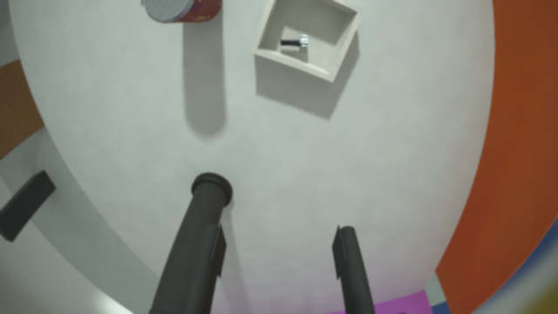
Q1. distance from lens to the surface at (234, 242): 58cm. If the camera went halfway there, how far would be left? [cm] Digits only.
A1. 29

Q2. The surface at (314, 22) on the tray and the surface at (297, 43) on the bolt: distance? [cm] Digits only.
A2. 4.5

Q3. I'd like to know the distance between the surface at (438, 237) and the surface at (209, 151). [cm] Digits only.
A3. 71.8

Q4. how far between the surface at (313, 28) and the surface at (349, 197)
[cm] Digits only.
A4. 35

